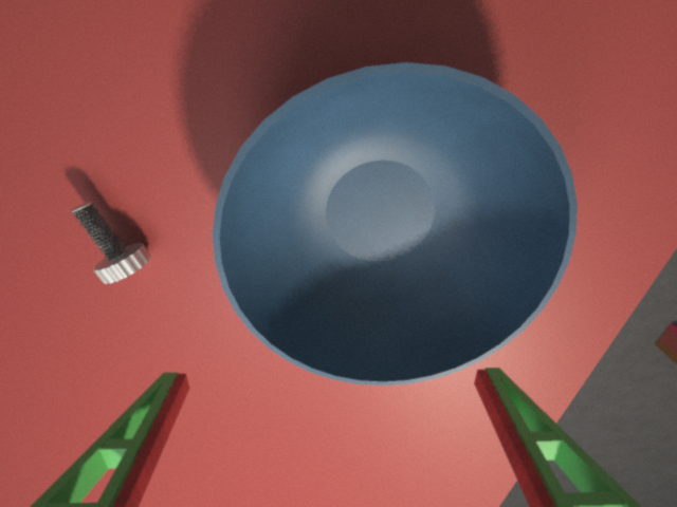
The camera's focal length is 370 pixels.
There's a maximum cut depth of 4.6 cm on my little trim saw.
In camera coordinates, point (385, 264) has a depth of 22.4 cm.
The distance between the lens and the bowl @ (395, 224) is 21.1 cm.
